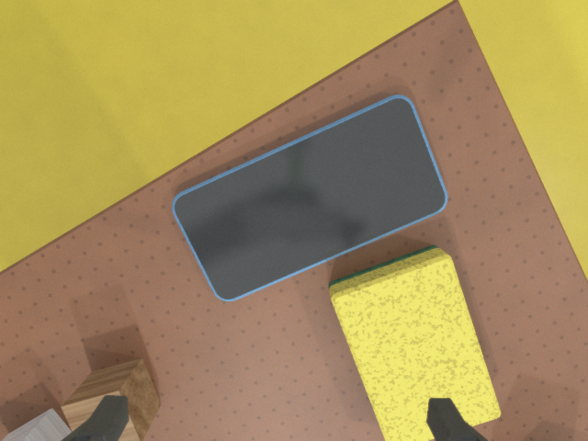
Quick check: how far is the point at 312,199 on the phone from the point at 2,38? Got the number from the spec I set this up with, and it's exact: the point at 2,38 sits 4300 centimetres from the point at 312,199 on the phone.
It looks closer to 106.9 centimetres, so I'd double-check that 4300 centimetres.

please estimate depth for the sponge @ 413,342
around 23.6 centimetres

